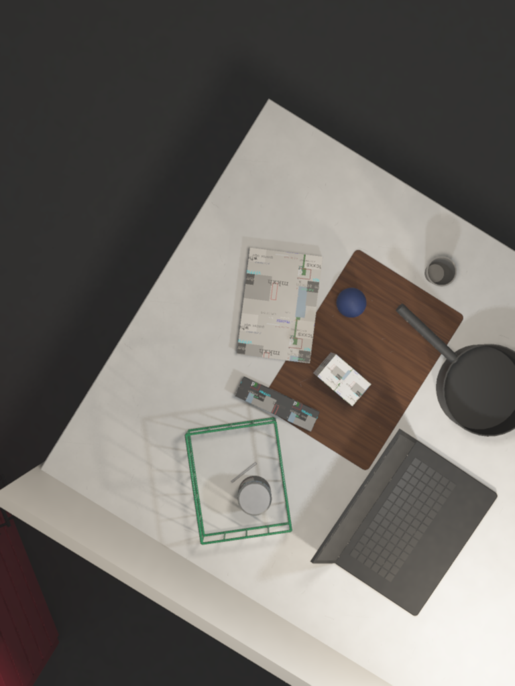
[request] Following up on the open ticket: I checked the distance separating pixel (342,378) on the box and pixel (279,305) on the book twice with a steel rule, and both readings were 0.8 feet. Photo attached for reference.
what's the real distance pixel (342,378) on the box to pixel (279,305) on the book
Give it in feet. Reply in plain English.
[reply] That's given as 0.8 feet.
